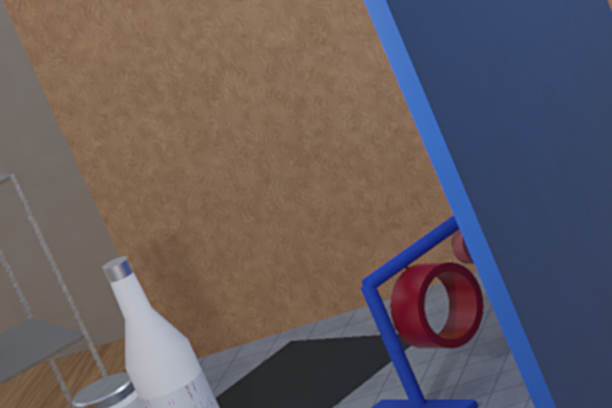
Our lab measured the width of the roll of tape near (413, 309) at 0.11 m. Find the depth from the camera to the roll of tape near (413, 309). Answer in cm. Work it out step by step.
Actual size = 11.0 cm (as stated)
Edges: (390, 305), (482, 305)
Size in pixels = 482 - 390 = 92 px
Focal length ≈ 3010 px
Distance = focal length * actual size / size in pixels = 3010 * 11.0 / 92 = 359.9 cm
